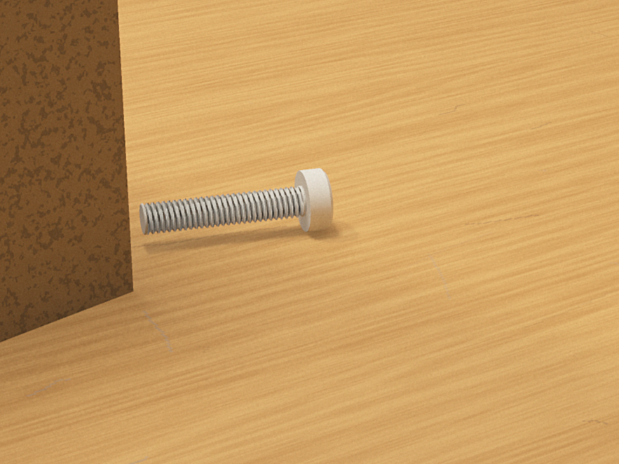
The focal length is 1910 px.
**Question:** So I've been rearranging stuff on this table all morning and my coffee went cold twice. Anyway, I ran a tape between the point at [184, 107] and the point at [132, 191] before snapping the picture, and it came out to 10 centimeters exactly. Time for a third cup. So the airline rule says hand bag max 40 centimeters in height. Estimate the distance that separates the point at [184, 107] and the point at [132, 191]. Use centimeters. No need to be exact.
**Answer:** 10

